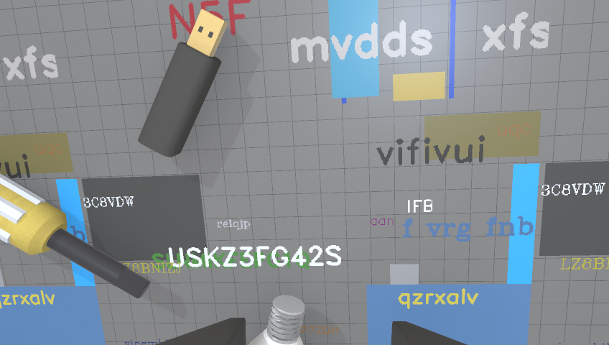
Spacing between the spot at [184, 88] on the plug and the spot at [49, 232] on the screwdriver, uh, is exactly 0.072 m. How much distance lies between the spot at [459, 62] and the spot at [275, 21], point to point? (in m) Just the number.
0.062
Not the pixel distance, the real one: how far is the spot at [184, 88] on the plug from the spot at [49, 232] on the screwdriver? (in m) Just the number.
0.072
